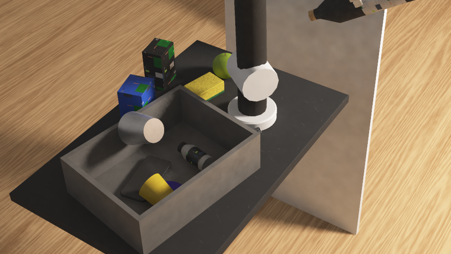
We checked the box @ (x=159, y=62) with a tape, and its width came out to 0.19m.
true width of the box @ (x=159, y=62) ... 0.19m.
